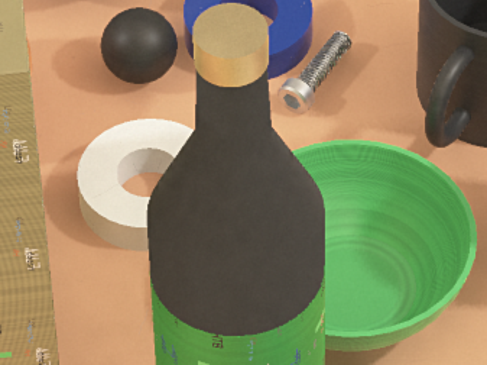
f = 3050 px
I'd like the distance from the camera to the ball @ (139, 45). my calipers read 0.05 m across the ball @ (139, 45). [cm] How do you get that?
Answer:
True size ≈ 5.0 cm (given)
Endpoints: (101, 45), (177, 45)
Apparent size = 177 − 101 = 76 px
Depth = focal length × true size ÷ apparent size = 3050 × 5.0 ÷ 76 = 200.7 cm
